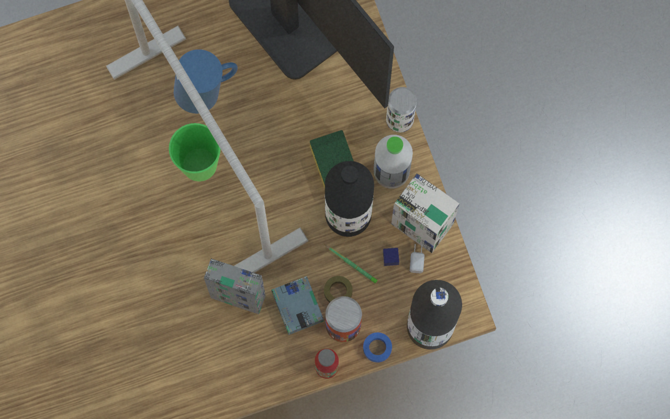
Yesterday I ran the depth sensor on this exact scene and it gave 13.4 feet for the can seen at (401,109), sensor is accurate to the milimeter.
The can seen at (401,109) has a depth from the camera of 13.4 feet.
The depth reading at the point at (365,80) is 13.3 feet.
